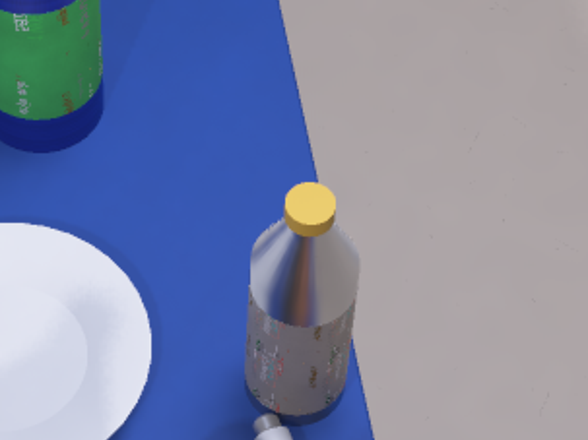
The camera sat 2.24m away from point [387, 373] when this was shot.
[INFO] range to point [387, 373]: 2.24m
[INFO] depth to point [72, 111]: 1.52m
